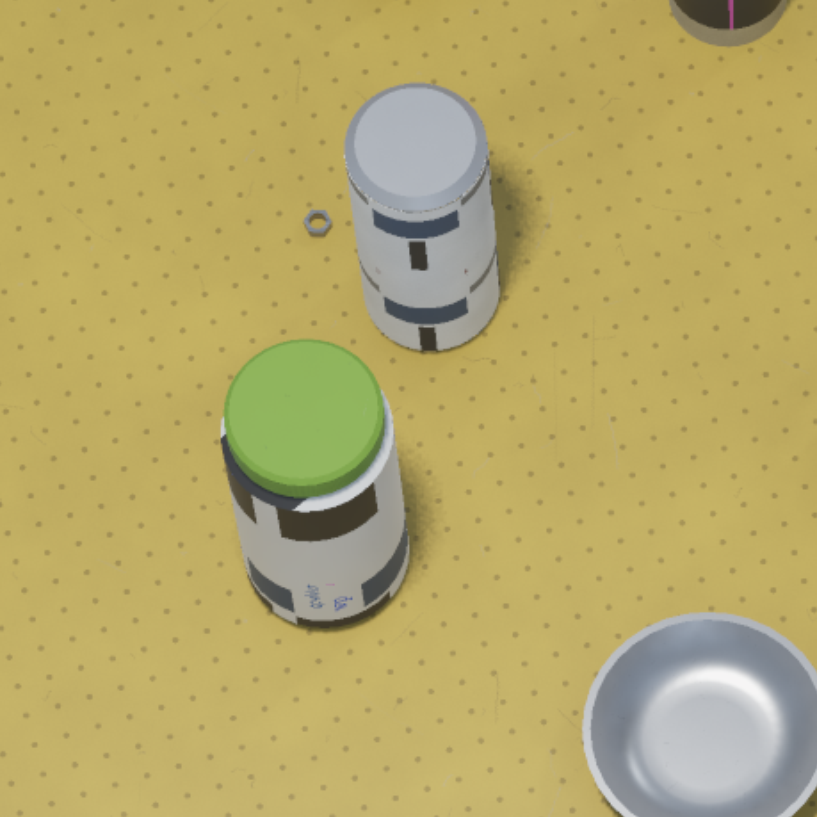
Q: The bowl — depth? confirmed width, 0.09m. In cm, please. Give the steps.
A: Actual size ≈ 9.0 cm, as given
Opposite edges: (622, 814), (792, 644)
Apparent size = √((792 - 622)² + (814 - 644)²) = 240 px
Focal length ≈ 6130 px
Distance from the camera = focal length × actual size / apparent size = 6130 × 9.0 / 240 = 229.9 cm
